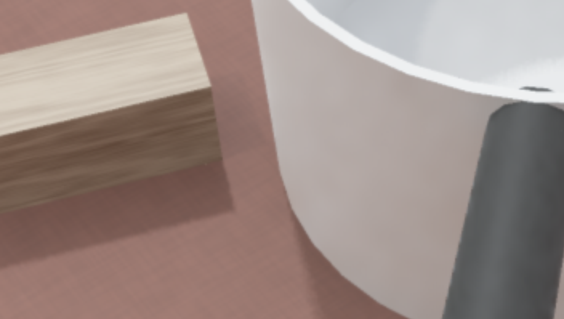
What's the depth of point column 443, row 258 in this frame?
Roughly 0.465 metres
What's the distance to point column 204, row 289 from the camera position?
Roughly 0.506 metres
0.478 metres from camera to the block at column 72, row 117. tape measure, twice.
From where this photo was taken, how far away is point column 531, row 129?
Roughly 0.376 metres
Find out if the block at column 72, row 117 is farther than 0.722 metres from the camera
No
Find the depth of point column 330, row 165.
Roughly 0.44 metres
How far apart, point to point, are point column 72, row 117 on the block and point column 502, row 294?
Roughly 0.173 metres
